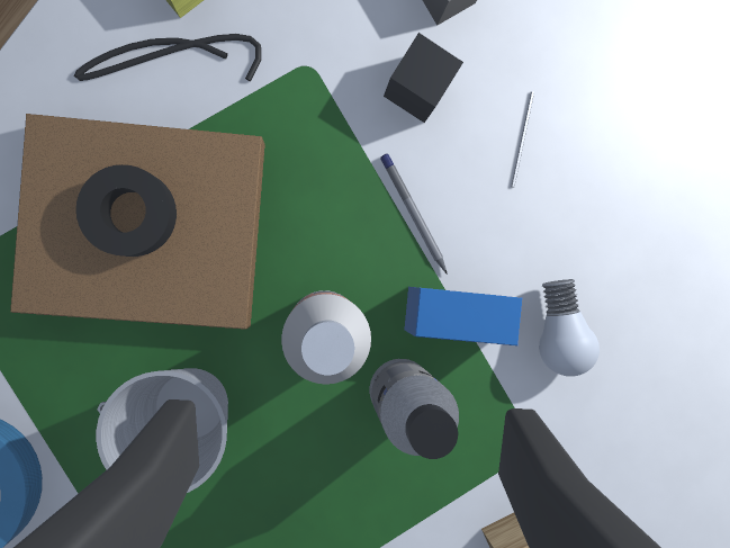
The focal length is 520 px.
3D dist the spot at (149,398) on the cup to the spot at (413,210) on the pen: 256 mm
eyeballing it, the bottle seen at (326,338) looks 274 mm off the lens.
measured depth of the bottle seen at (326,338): 289 mm
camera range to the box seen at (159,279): 388 mm
